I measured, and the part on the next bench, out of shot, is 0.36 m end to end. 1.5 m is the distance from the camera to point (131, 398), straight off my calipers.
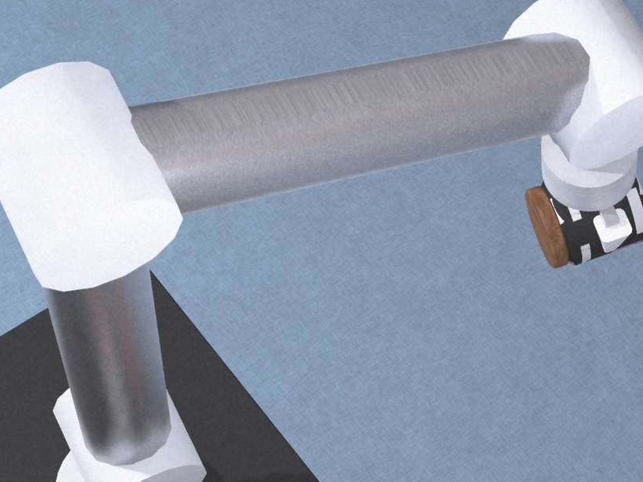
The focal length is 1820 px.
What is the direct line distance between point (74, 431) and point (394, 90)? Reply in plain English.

0.52 m

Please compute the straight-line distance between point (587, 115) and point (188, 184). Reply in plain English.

0.36 m

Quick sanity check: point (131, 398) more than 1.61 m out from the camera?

No

